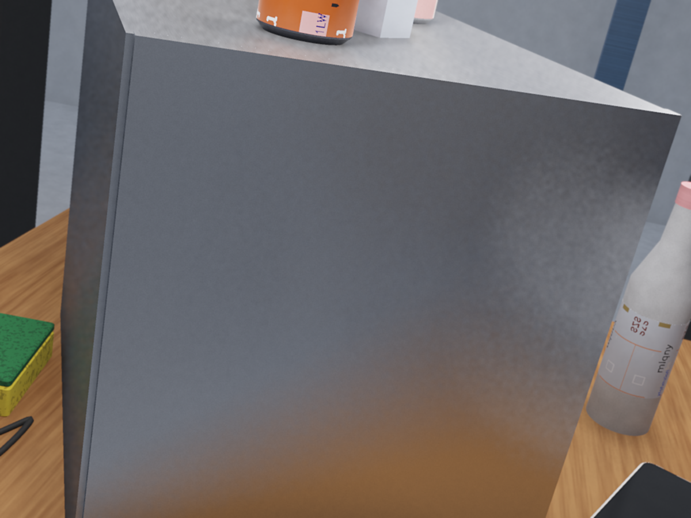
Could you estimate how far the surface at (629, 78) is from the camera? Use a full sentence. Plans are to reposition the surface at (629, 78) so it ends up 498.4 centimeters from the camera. Measured from the camera, the surface at (629, 78) is 393.2 centimeters away.
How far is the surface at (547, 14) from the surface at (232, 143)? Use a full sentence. The vector from the surface at (547, 14) to the surface at (232, 143) has a length of 369 centimeters.
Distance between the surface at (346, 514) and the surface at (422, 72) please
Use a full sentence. A straight line from the surface at (346, 514) to the surface at (422, 72) would be 26.3 centimeters long.
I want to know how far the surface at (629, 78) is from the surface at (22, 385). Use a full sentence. A straight line from the surface at (629, 78) to the surface at (22, 385) would be 369.3 centimeters long.
